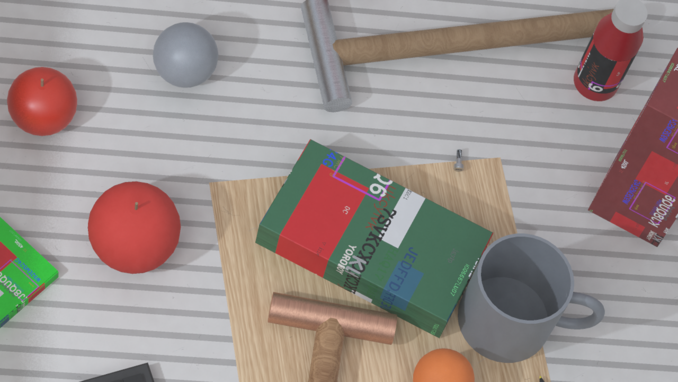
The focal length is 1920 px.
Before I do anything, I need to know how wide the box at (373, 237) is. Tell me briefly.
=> The box at (373, 237): about 11 cm.
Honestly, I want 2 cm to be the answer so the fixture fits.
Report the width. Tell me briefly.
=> Looks like 11 cm.
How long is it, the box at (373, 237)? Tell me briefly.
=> Looks like 18 cm.
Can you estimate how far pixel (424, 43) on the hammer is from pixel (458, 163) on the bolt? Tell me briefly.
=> About 12 cm.
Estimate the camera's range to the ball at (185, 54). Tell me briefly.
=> It's about 173 cm away.
